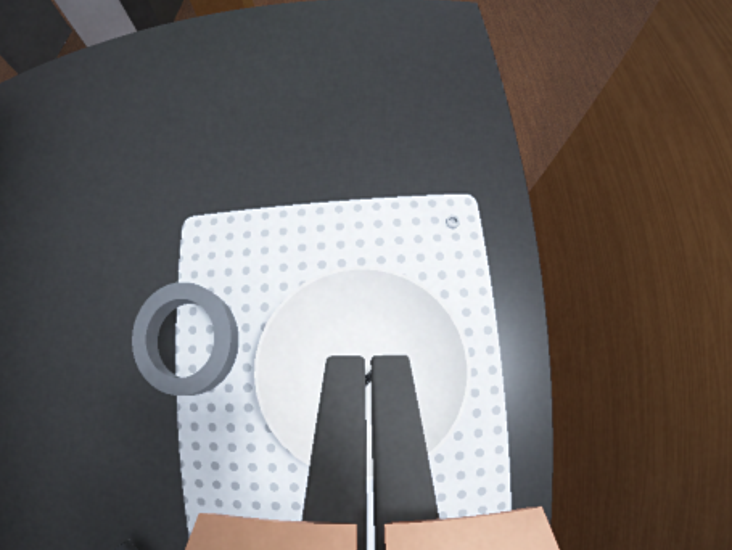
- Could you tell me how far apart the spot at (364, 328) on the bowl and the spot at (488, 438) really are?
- 15.7 cm
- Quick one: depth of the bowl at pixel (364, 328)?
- 36.3 cm
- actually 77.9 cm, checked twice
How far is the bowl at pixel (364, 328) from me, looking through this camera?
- 77.9 cm
